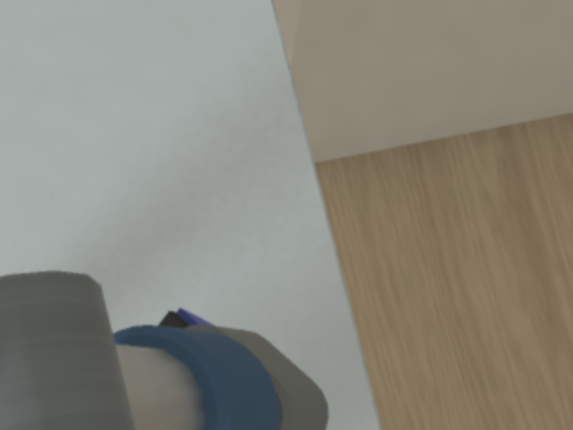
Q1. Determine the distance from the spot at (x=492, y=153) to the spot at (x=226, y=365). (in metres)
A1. 1.447 metres

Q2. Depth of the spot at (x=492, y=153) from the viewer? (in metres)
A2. 1.833 metres

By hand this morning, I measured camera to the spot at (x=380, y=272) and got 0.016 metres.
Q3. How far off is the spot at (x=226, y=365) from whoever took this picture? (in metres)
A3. 0.418 metres

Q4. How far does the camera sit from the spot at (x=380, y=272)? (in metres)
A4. About 1.77 metres, going by the photo. Is 0.016 metres a typo?

